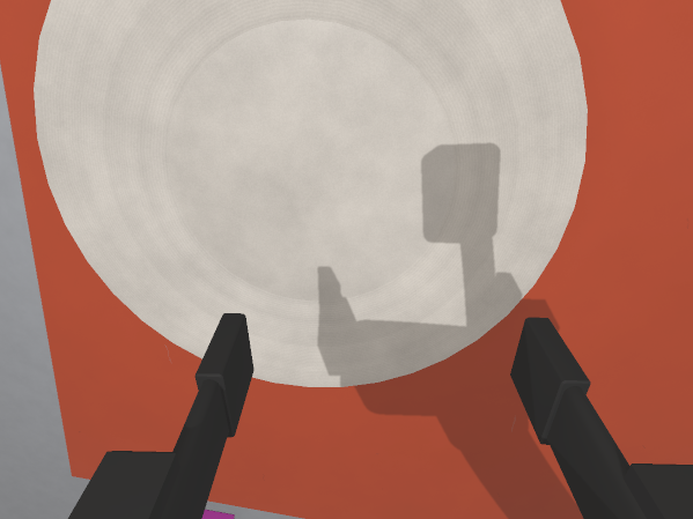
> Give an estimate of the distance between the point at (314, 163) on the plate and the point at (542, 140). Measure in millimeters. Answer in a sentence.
The distance from the point at (314, 163) on the plate to the point at (542, 140) is 113 millimetres.
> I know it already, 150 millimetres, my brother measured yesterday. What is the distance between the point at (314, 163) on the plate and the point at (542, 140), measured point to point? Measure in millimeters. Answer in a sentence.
Between the point at (314, 163) on the plate and the point at (542, 140), the distance is 150 millimetres.
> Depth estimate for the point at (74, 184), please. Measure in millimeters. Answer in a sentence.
The distance from the camera to the point at (74, 184) is 290 millimetres.
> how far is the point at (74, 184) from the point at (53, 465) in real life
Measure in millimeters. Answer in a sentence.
The 3D distance between the point at (53, 465) and the point at (74, 184) comes to 2550 millimetres.
